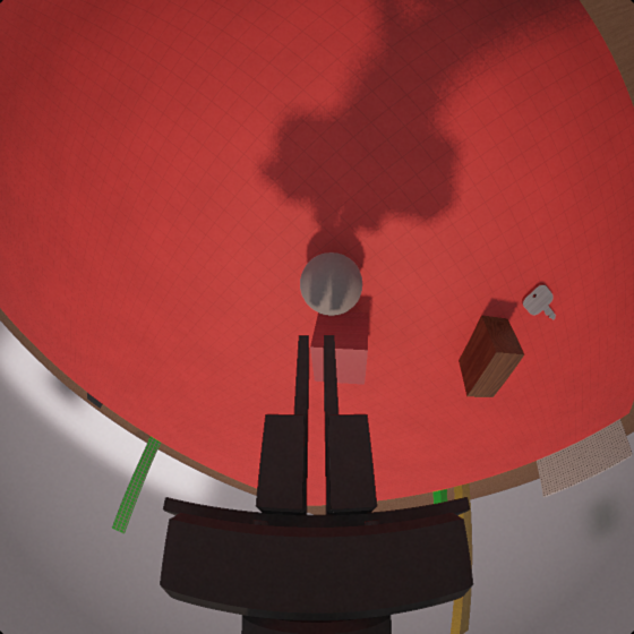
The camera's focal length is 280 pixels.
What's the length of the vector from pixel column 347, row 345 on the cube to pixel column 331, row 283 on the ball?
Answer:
About 5.1 cm.
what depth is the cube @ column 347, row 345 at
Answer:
About 18.6 cm.
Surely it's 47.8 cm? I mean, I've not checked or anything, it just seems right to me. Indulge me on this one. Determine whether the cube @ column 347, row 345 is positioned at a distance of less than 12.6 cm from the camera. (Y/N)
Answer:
N.
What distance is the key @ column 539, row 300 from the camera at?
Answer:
About 17.1 cm.
